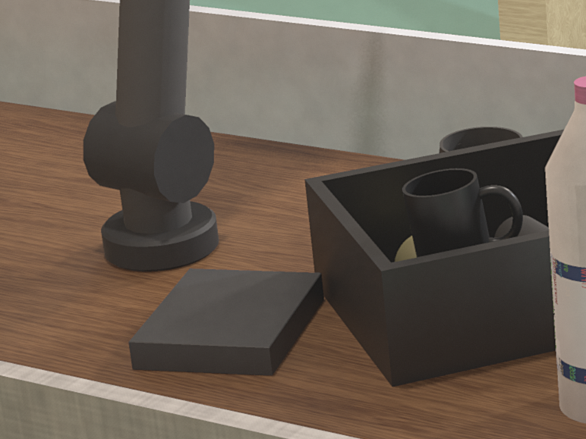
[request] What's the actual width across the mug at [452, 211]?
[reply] around 0.1 m
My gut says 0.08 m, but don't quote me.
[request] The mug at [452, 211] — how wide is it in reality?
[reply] around 0.1 m
